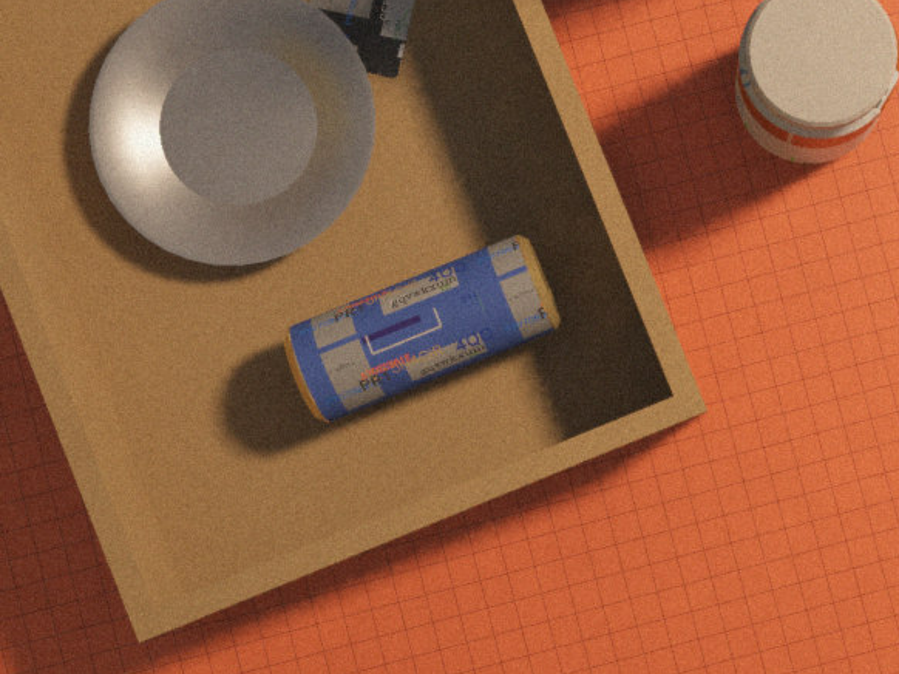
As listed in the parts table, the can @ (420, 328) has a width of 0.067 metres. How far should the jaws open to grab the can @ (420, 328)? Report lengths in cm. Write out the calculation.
True size ~ 6.7 cm (as stated)
No estimate is needed, so the answer is 6.7 cm.
